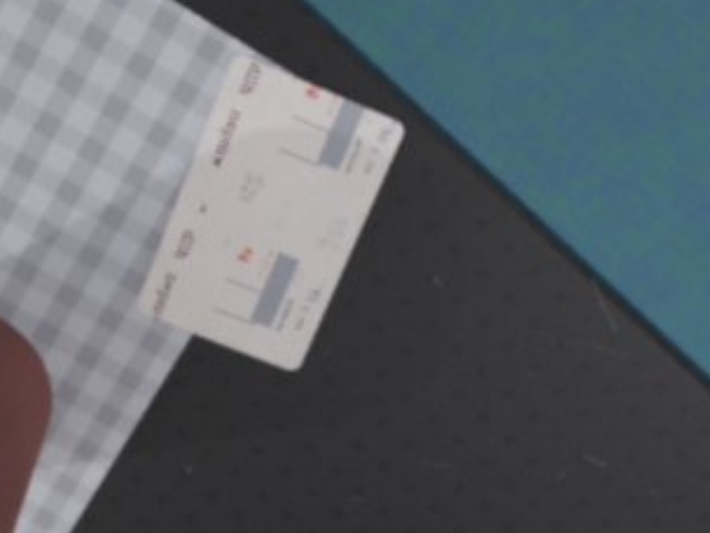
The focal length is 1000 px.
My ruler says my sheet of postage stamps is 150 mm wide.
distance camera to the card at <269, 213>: 301 mm
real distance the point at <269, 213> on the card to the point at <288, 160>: 18 mm
